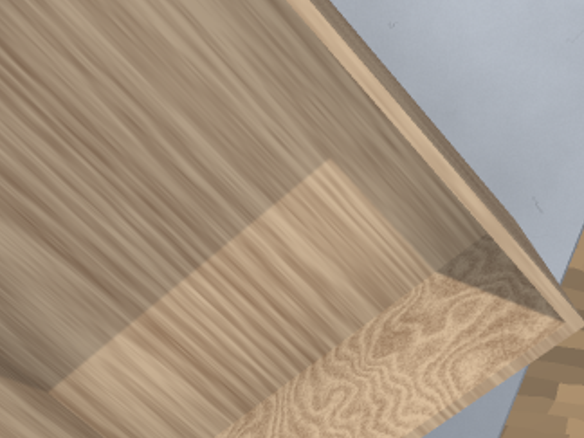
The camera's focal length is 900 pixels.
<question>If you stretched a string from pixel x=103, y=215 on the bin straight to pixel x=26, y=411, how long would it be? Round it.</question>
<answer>around 8 centimetres</answer>
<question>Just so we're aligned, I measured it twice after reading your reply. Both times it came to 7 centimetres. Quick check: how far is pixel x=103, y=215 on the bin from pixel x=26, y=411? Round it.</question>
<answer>7 centimetres</answer>
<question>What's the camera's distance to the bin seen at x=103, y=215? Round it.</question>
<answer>around 28 centimetres</answer>
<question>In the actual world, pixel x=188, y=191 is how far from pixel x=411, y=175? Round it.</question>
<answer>around 7 centimetres</answer>
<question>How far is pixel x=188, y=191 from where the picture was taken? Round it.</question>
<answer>around 27 centimetres</answer>
